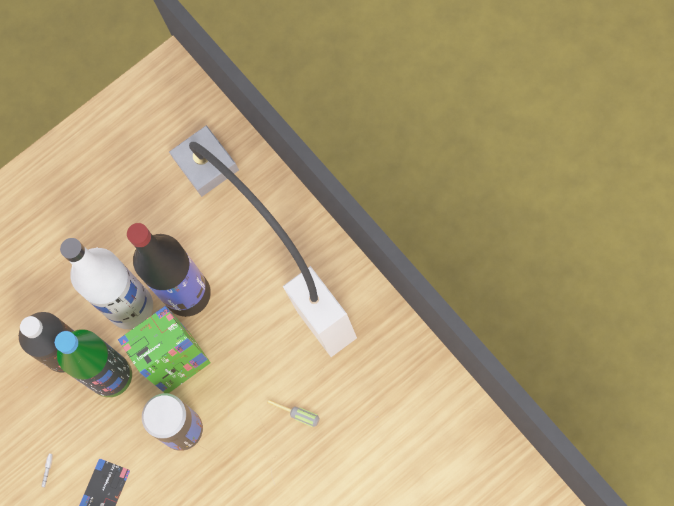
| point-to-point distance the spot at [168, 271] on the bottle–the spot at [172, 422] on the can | 0.22 m |
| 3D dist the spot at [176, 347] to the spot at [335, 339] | 0.24 m |
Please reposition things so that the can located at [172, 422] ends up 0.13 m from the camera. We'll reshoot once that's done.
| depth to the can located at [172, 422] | 1.84 m |
